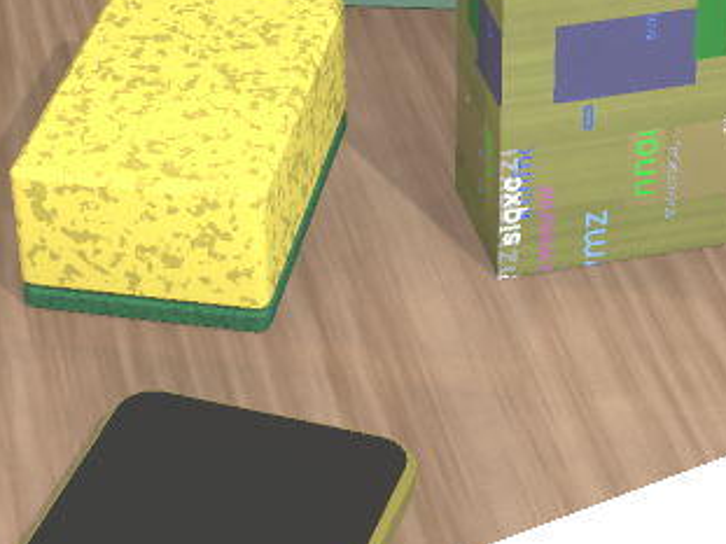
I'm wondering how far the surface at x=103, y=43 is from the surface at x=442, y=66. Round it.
0.11 m.

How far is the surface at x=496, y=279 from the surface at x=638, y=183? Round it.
0.04 m.

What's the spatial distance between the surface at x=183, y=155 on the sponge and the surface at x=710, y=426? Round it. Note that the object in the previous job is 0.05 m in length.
0.14 m.

